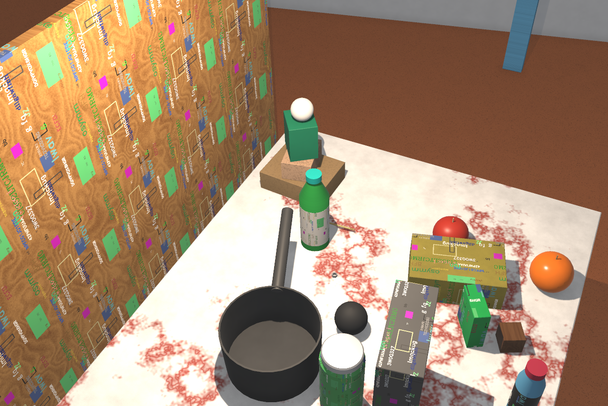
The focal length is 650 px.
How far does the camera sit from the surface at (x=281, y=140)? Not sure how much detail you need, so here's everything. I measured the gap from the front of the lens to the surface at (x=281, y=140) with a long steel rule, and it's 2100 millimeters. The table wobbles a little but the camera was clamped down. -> 2100 millimeters
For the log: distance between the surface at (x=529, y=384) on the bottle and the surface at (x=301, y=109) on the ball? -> Around 882 millimeters
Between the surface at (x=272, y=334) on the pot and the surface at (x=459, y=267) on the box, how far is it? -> Around 482 millimeters
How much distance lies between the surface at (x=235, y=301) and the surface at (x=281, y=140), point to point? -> Around 759 millimeters
